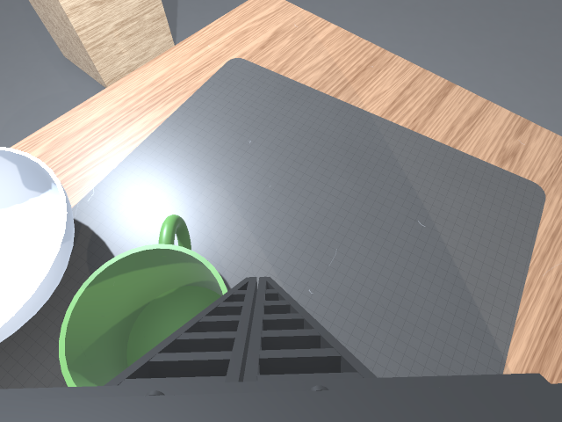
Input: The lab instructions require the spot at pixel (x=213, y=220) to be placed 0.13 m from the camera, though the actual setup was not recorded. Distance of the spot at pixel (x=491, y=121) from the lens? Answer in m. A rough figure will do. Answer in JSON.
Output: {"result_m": 0.37}
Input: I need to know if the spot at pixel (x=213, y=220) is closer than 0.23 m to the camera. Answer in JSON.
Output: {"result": false}
